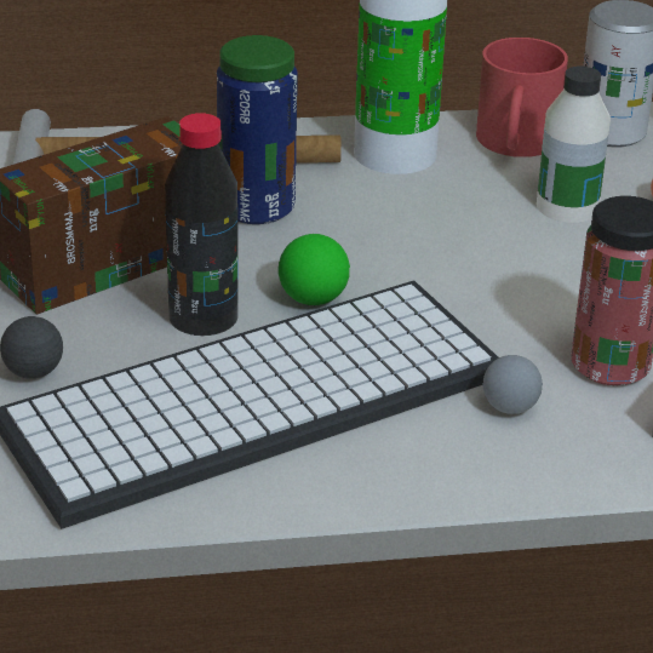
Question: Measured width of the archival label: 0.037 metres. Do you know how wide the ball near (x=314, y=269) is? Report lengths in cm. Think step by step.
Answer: Distance ≈ 132.4 cm
Edge pixels: (279, 269), (349, 269)
Size in the image = 349 - 279 = 70 px
Focal length ≈ 1700 px
Actual size = distance · size in the image / focal length = 132.4 · 70 / 1700 = 5.5 cm
